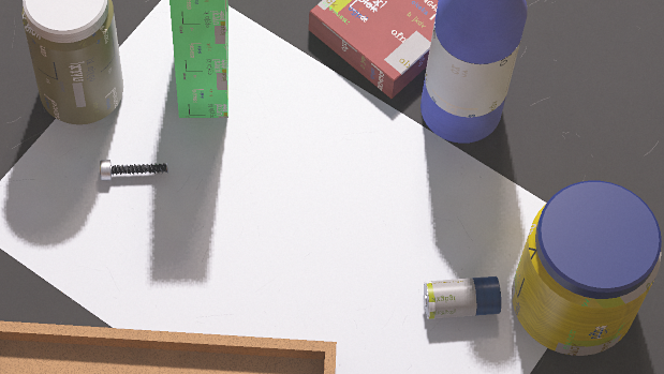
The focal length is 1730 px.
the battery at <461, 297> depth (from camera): 1195 millimeters
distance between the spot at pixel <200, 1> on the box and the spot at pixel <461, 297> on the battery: 271 millimeters
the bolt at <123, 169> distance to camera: 1244 millimeters
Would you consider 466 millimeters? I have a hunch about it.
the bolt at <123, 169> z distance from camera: 1244 millimeters
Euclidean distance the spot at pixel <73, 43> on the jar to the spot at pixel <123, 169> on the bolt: 117 millimeters
